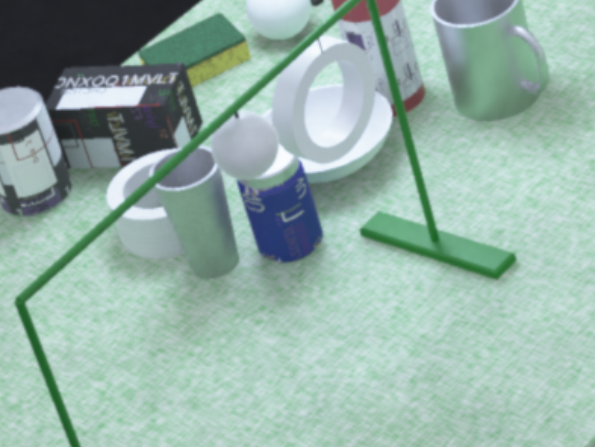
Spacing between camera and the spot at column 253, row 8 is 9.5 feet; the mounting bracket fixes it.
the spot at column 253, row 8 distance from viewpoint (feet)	9.5
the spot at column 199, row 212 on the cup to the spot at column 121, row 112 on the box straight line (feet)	0.7
